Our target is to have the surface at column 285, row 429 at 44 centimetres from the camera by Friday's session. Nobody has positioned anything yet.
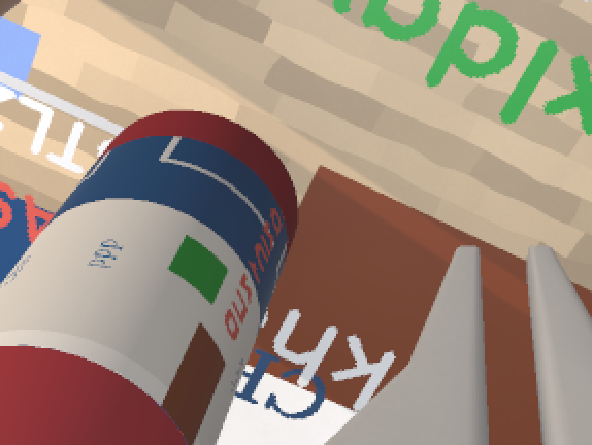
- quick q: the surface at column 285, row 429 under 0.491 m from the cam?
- yes
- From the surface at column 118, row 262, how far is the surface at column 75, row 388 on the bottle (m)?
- 0.037 m
